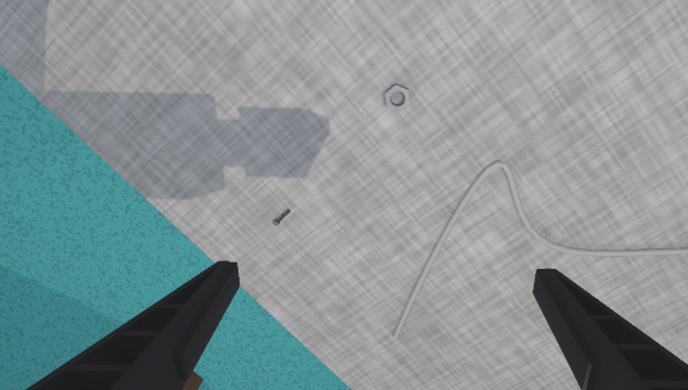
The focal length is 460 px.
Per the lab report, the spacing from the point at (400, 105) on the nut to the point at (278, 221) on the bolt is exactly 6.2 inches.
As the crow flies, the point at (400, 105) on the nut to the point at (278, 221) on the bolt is 6.2 inches.
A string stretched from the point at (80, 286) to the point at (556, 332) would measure 73.8 inches.
